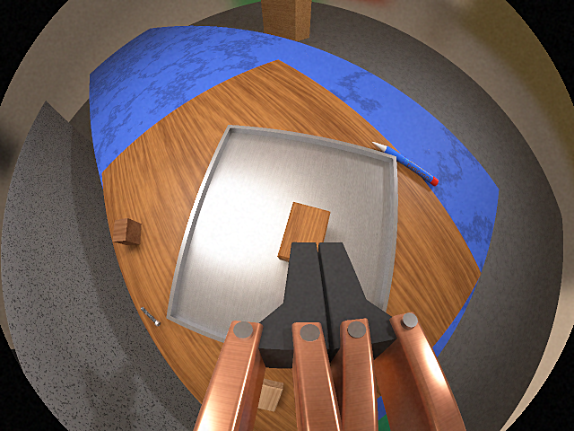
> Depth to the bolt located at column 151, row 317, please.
6.3 inches
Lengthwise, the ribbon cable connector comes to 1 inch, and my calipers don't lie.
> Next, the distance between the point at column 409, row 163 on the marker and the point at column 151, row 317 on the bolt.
14.5 inches
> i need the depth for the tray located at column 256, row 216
7.7 inches
